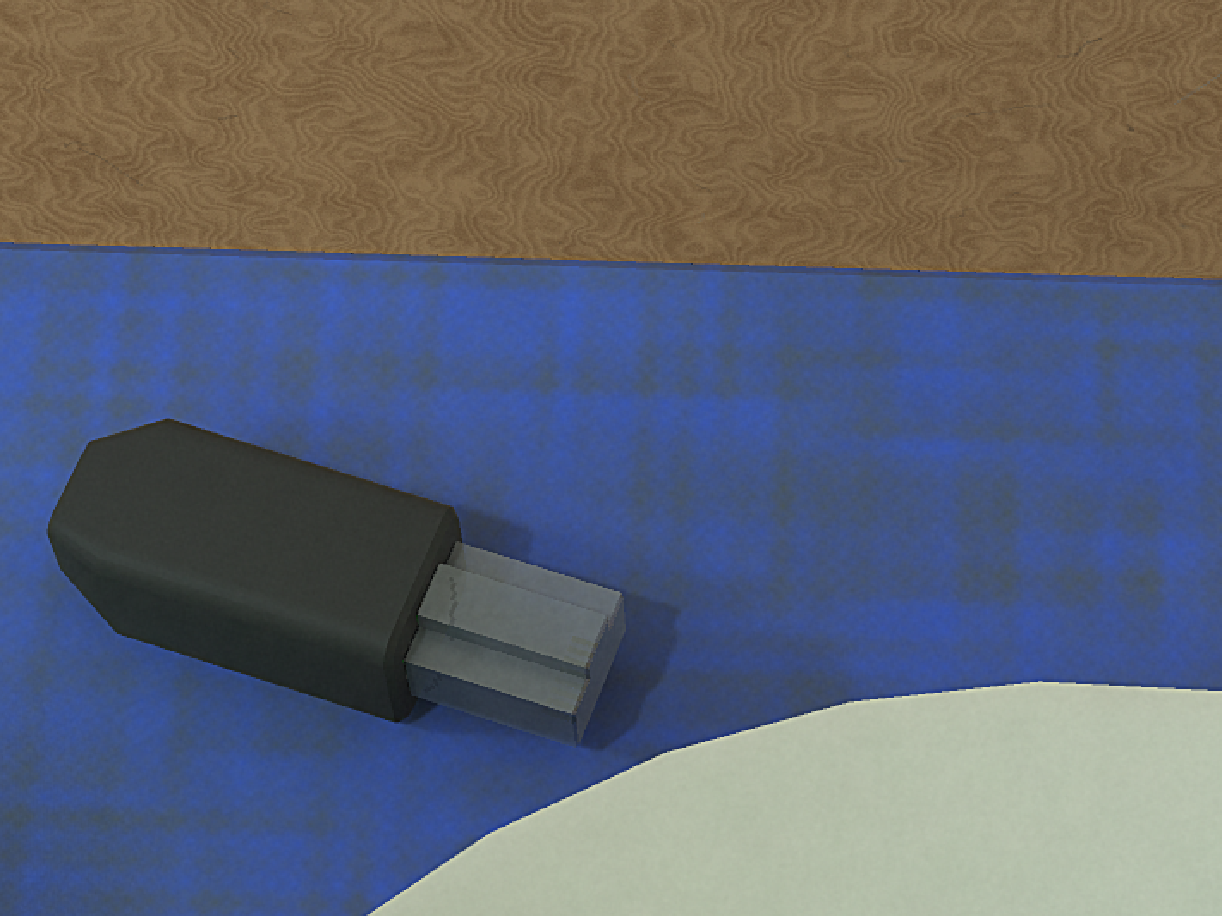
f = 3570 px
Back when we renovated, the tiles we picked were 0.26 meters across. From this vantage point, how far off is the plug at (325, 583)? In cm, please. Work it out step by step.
Actual size ≈ 4.8 cm
Endpoints: (60, 498), (607, 673)
Size in pixels = √((607 − 60)² + (673 − 498)²) = 574 px
Distance = focal length × actual size ÷ size in pixels = 3570 × 4.8 ÷ 574 = 29.9 cm
